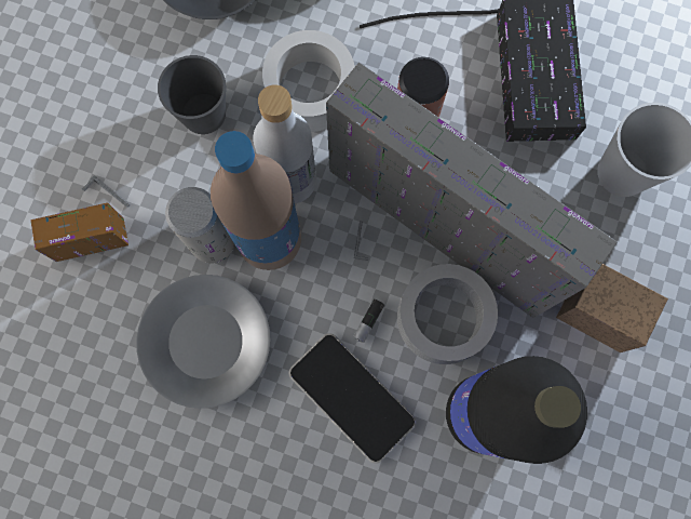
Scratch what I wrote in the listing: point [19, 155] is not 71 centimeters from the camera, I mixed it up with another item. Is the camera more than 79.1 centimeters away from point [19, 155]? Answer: yes
